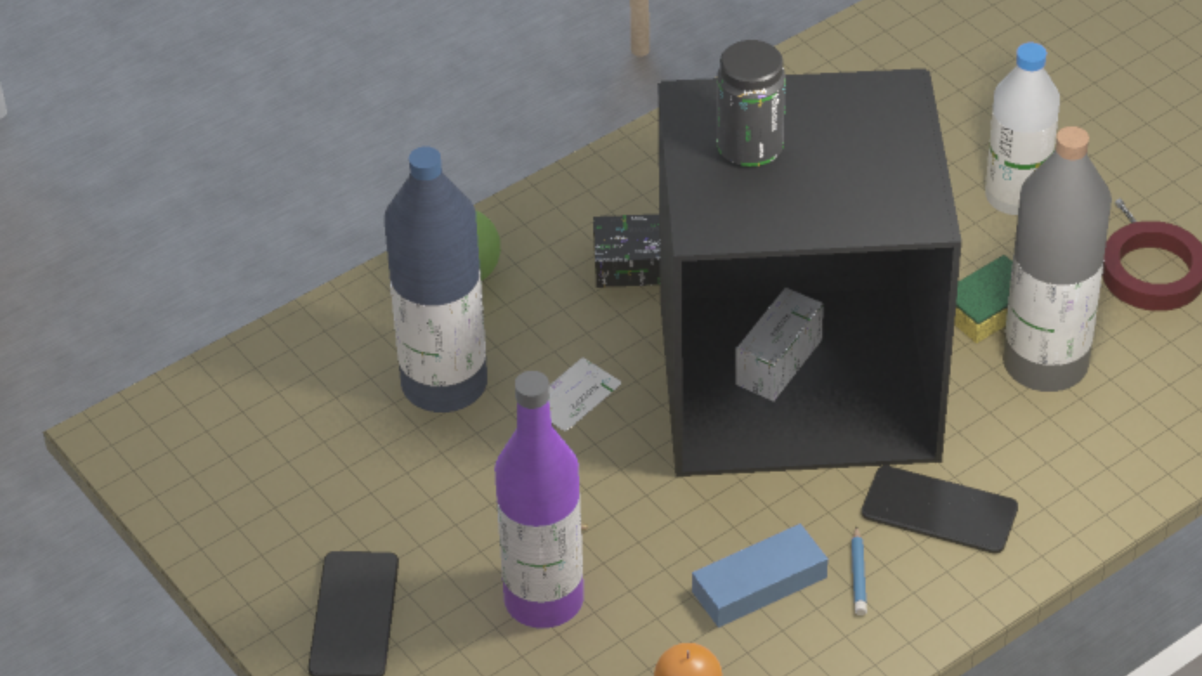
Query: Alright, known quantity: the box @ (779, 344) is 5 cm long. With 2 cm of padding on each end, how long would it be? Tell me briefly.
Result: It works out to 9 cm.
